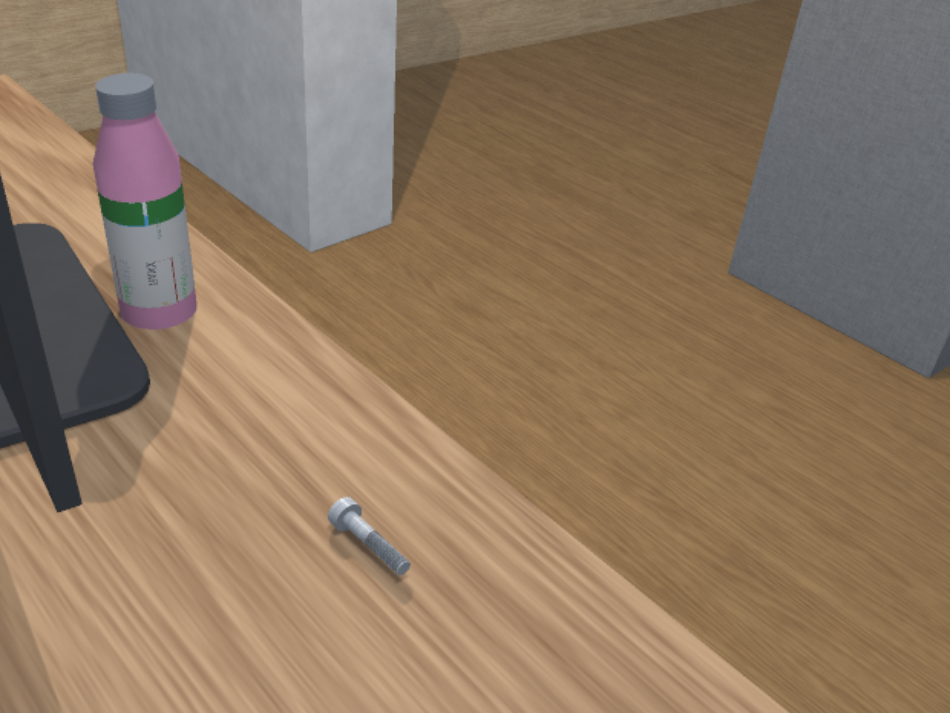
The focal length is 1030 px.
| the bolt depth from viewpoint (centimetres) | 47.3 |
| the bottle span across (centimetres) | 4.5 |
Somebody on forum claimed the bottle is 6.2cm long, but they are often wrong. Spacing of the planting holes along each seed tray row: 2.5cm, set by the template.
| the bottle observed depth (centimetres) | 55.8 |
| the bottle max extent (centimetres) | 14 |
